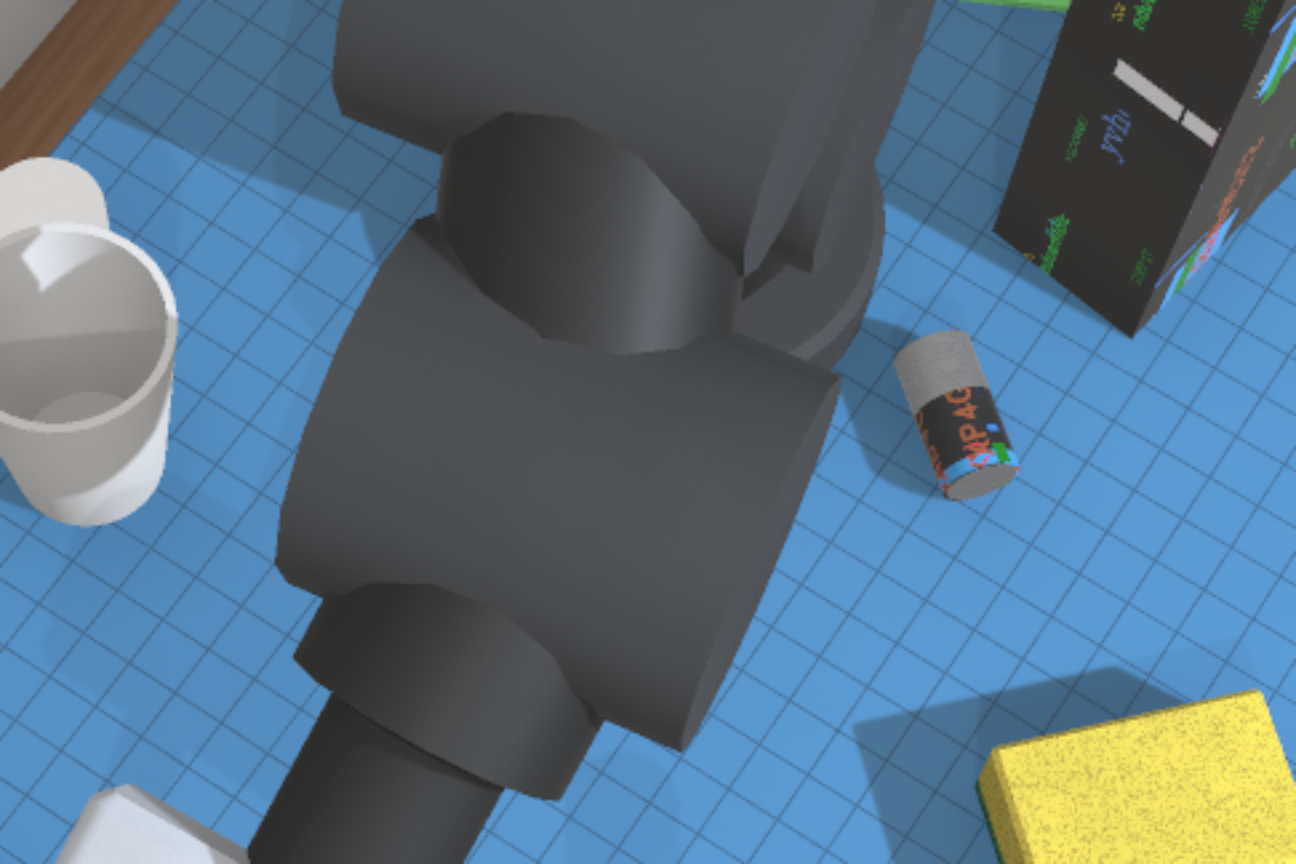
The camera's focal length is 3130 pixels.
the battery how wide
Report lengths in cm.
2.5 cm

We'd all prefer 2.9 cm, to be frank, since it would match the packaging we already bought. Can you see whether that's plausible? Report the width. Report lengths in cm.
2.5 cm

